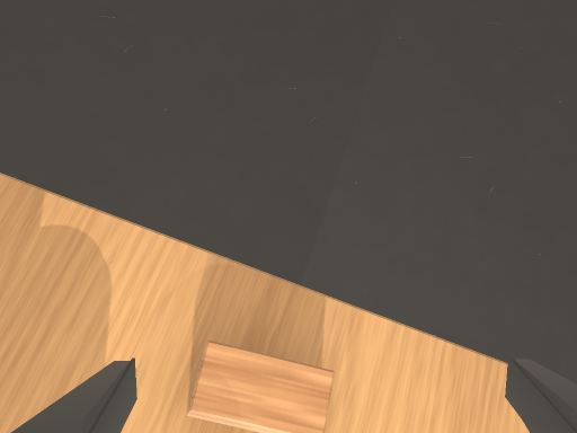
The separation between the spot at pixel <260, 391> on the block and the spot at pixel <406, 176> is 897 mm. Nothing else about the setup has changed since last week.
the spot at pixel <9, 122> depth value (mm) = 1038
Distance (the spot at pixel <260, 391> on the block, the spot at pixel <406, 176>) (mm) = 897
